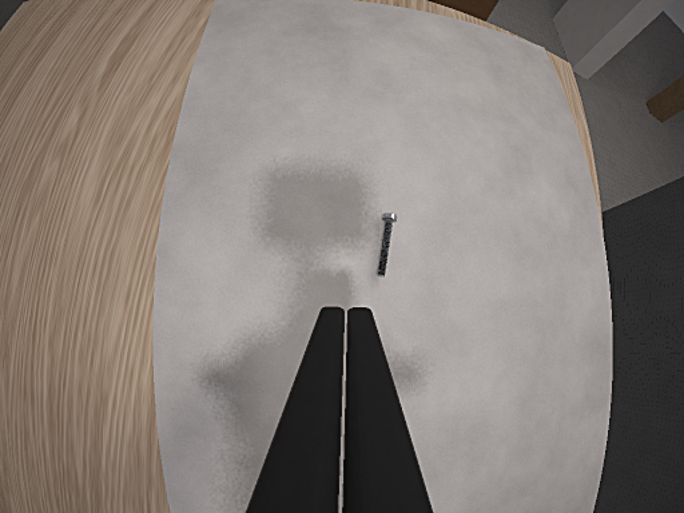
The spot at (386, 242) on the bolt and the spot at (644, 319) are 54cm apart.
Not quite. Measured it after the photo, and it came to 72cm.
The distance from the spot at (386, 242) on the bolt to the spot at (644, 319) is 72cm.
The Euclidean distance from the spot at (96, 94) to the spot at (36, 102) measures 9cm.
